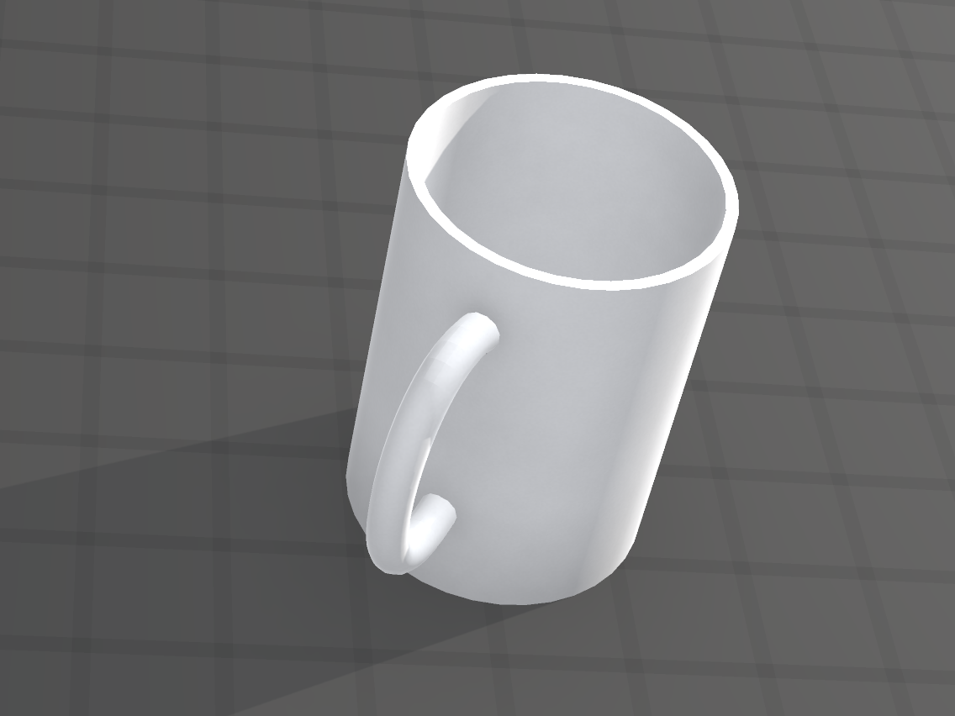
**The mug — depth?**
0.513 m.

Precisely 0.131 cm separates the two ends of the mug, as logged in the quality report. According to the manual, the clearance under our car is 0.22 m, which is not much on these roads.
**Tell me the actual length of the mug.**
Roughly 0.131 m. The 0.131 cm figure must have the wrong number or unit.

